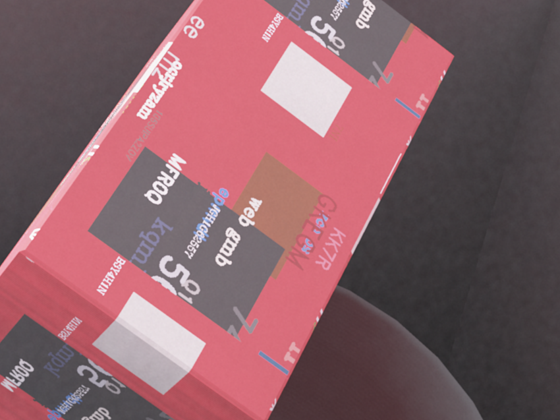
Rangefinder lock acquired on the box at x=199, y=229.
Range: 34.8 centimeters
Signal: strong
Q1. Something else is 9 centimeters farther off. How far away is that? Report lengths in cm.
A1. 43.8

